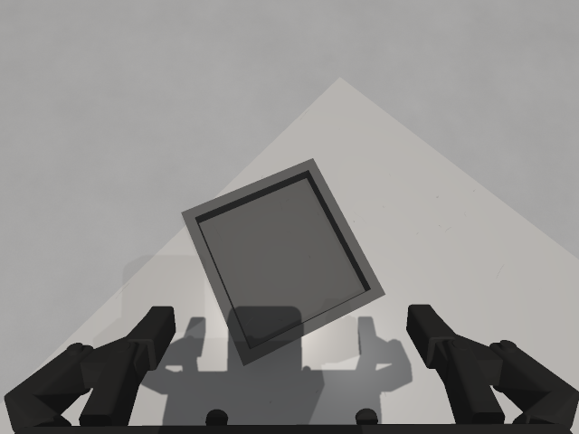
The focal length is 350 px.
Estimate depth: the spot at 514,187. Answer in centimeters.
Maybe 26 centimetres.
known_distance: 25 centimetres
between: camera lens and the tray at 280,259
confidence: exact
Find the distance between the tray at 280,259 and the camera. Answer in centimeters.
You said it's 25 centimetres.
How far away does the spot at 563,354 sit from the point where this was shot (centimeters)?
24.4 centimetres.
